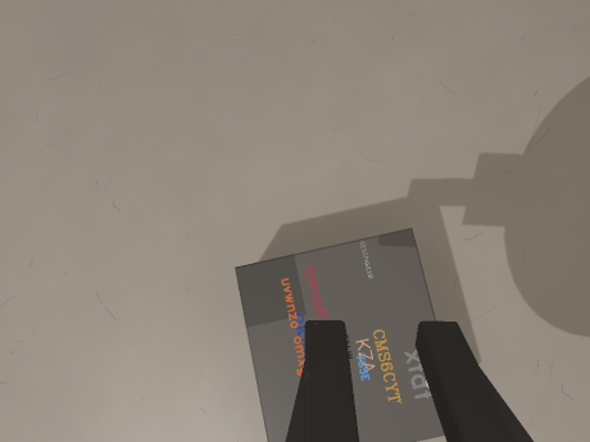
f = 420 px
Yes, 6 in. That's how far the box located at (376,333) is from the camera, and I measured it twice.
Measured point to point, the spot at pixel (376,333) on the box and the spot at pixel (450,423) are 3 in apart.
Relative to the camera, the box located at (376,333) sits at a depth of 6 in.
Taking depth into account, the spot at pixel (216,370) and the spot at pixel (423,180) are 5 in apart.
